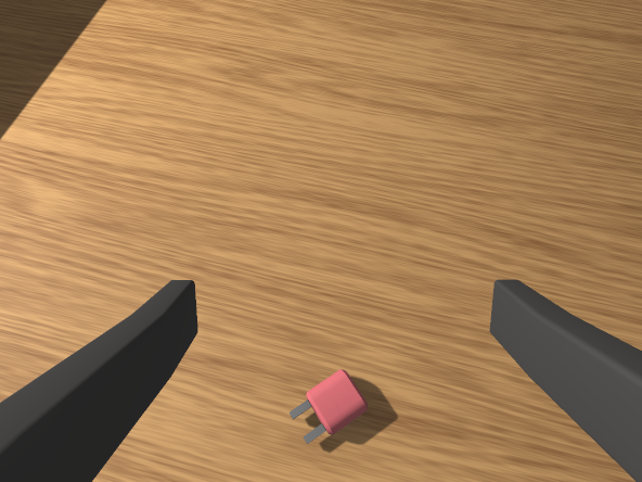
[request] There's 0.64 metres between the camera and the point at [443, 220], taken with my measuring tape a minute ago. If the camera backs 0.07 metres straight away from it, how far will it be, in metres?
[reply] 0.71 metres.
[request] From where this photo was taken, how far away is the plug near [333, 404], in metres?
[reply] 0.49 metres.
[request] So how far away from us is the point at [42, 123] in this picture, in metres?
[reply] 0.71 metres.
